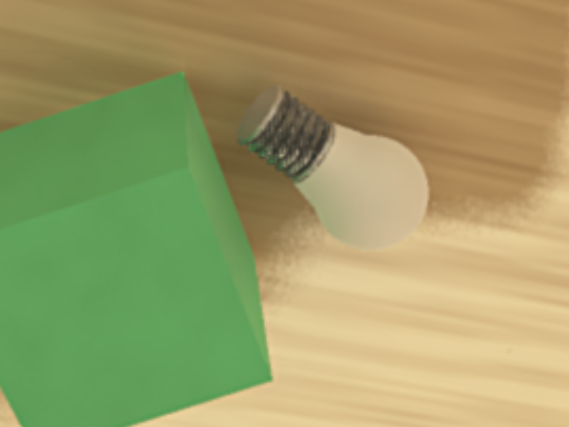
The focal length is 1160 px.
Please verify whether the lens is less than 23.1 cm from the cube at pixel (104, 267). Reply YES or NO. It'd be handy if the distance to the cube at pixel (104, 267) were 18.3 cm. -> YES
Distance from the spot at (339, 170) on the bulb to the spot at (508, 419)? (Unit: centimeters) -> 9 cm
